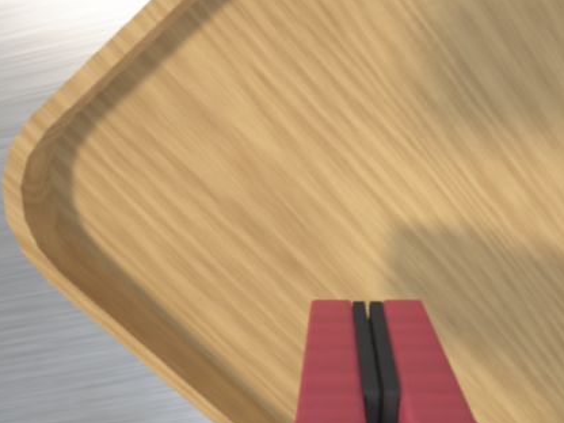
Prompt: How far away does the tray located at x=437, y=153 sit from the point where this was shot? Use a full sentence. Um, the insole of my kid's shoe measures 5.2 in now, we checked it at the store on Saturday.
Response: The tray located at x=437, y=153 has a depth from the camera of 4.9 in.

